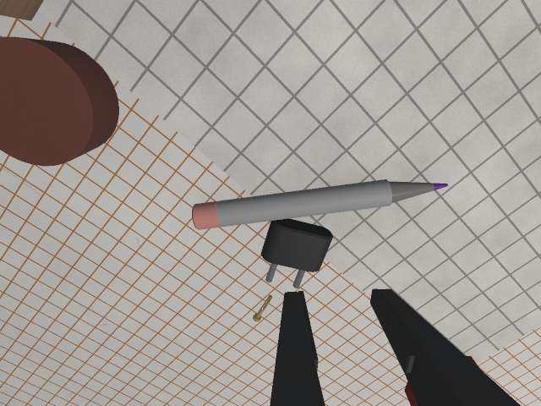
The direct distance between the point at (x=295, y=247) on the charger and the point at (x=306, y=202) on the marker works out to 1.2 in.
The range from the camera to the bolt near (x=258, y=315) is 8.9 in.
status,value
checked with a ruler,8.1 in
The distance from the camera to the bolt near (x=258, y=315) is 8.1 in.
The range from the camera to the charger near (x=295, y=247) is 6.7 in.
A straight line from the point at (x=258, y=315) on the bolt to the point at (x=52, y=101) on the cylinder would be 6.4 in long.
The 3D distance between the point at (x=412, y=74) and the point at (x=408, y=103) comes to 0.5 in.
